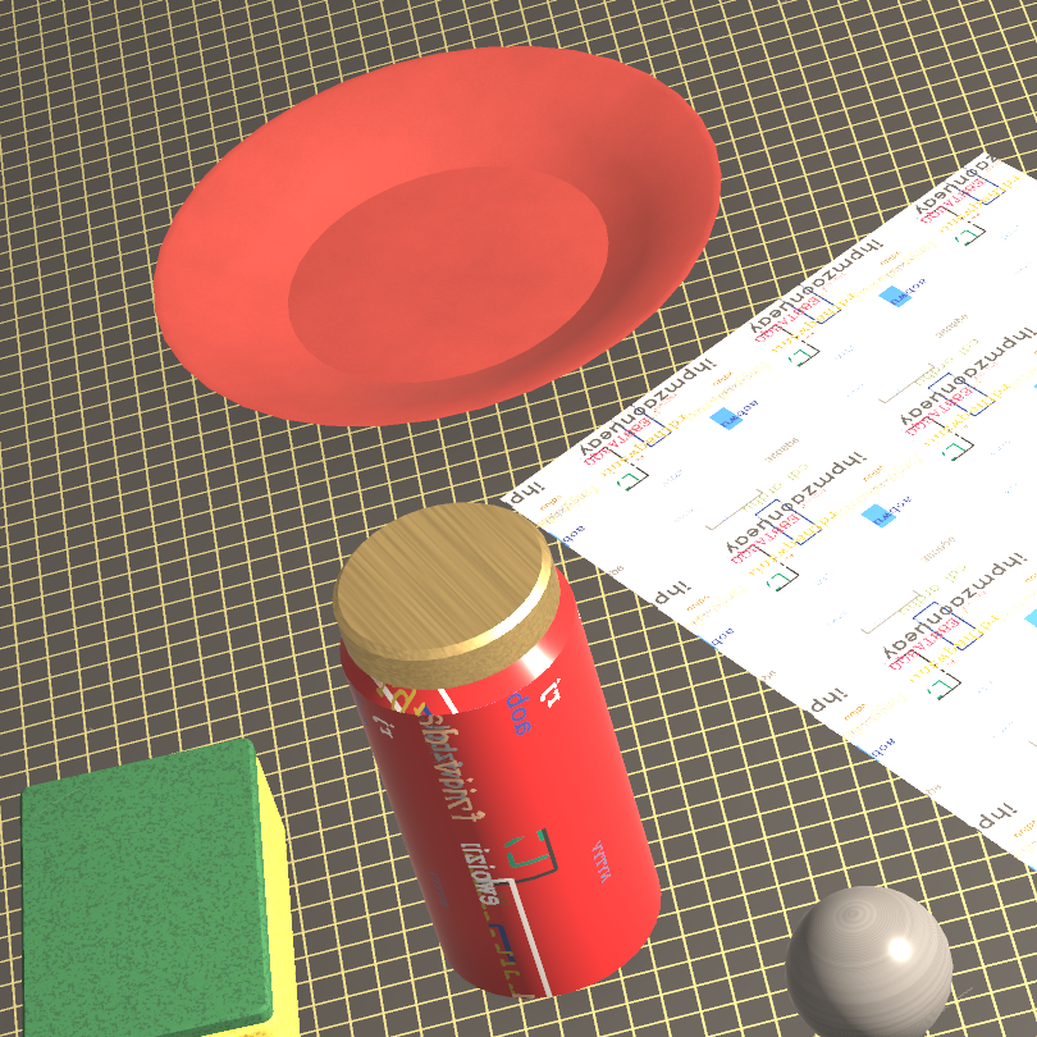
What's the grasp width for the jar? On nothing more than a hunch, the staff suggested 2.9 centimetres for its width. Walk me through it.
Depth: about 122.4 cm
Opposite edges: (385, 787), (609, 713)
Span in the image = sqrt((609 - 385)^2 + (787 - 713)^2) = 236 px
Focal length: about 4500 px
Real span = depth * span in the image / focal length = 122.4 * 236 / 4500 = 6.4 cm
